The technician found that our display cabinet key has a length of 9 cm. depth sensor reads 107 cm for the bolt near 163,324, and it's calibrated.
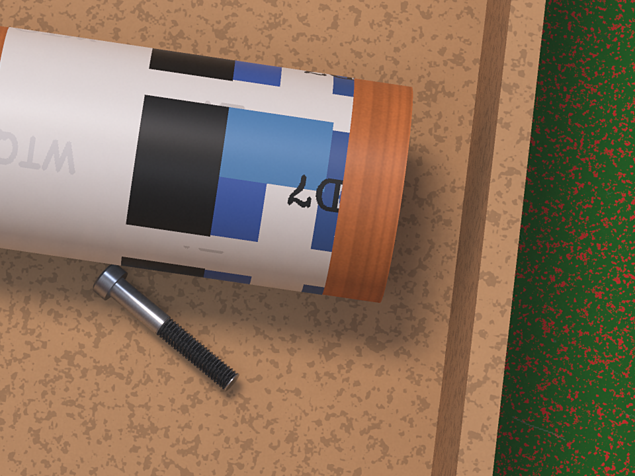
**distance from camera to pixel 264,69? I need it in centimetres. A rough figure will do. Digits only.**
105

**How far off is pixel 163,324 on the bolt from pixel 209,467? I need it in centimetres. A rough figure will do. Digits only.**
4

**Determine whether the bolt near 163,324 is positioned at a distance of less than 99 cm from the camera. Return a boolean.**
False

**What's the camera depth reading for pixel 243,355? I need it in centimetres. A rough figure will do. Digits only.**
108

